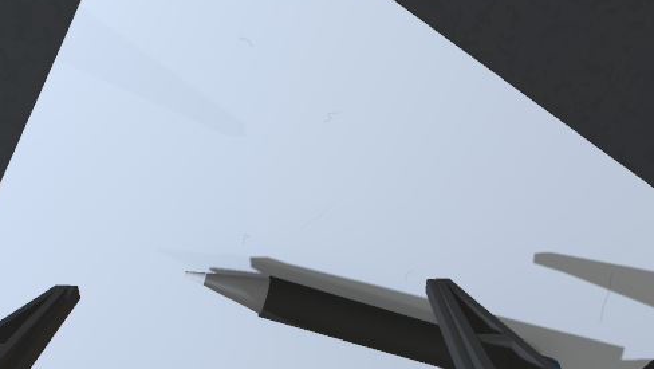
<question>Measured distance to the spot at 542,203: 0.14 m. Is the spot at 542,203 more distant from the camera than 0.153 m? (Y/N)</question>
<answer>N</answer>
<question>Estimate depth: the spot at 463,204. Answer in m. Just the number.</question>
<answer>0.139</answer>
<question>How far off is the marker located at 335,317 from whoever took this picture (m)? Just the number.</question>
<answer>0.139</answer>
